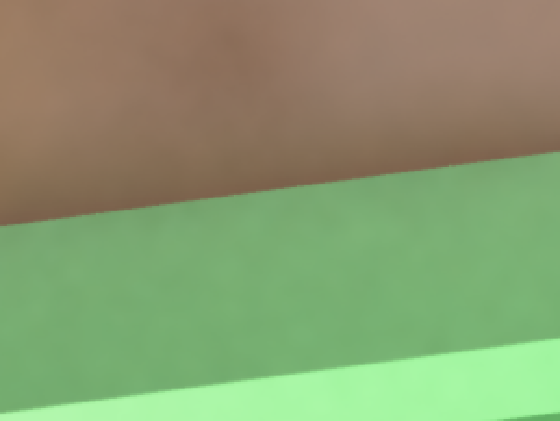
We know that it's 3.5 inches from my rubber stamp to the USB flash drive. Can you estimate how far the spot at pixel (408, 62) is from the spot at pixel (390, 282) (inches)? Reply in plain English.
A straight line from the spot at pixel (390, 282) to the spot at pixel (408, 62) would be 2.9 inches long.
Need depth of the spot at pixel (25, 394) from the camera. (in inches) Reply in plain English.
Relative to the camera, the spot at pixel (25, 394) sits at a depth of 2.7 inches.
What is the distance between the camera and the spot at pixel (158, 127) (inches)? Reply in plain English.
The depth at the spot at pixel (158, 127) is 5.8 inches.
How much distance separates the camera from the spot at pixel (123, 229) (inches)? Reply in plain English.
The distance from the camera to the spot at pixel (123, 229) is 5.2 inches.
